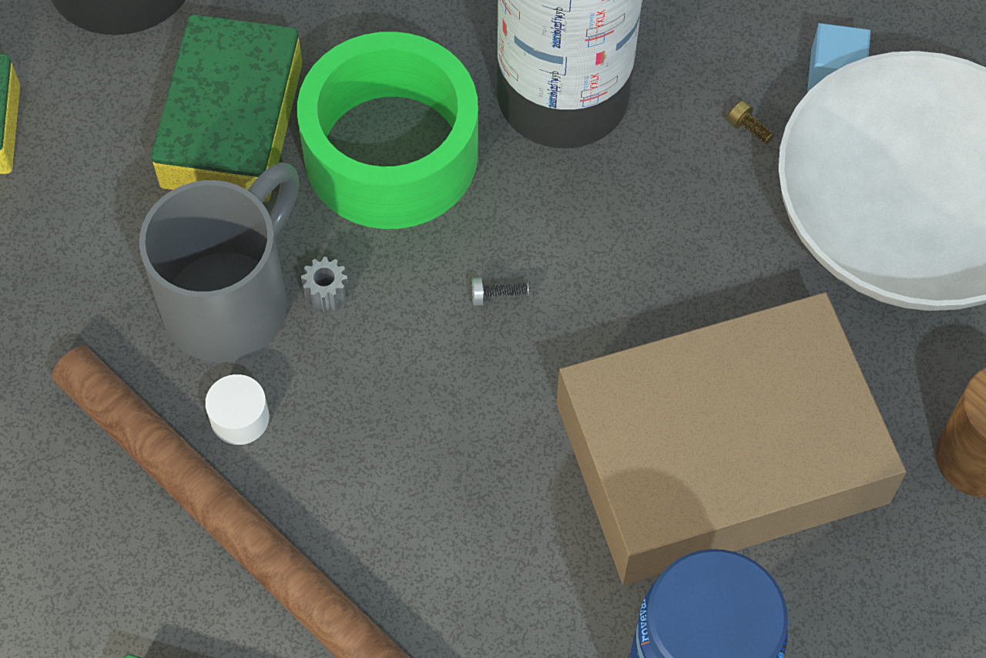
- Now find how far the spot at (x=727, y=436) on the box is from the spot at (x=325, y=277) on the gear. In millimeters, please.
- 236 millimetres
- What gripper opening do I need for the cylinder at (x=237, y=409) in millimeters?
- 30 millimetres
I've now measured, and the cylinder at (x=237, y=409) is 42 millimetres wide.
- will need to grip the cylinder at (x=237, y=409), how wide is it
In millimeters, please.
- 42 millimetres
